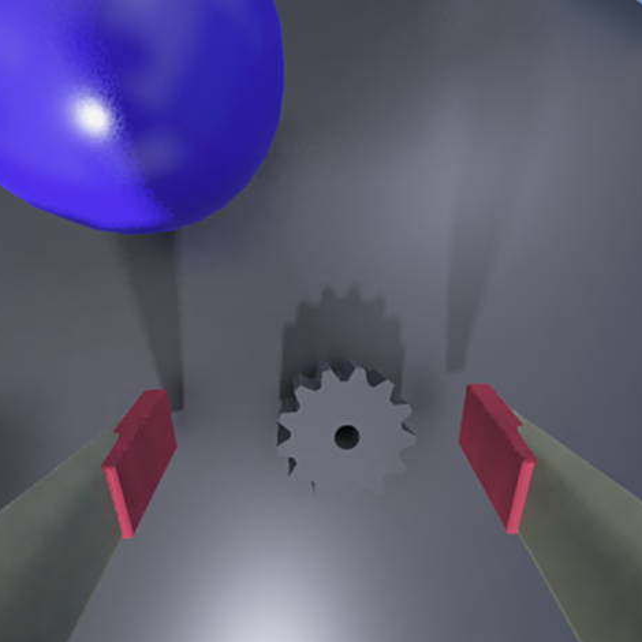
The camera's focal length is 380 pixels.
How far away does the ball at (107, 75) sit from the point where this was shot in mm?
51 mm

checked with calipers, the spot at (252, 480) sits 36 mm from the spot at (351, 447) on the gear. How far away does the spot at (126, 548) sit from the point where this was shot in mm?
114 mm

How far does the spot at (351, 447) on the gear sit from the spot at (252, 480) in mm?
36 mm

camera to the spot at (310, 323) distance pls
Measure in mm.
115 mm

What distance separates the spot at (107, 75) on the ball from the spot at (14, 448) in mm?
111 mm

